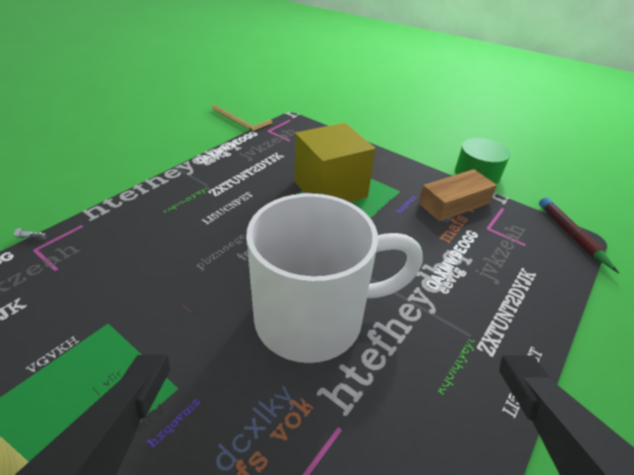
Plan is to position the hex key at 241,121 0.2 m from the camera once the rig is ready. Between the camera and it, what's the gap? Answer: approx. 0.491 m
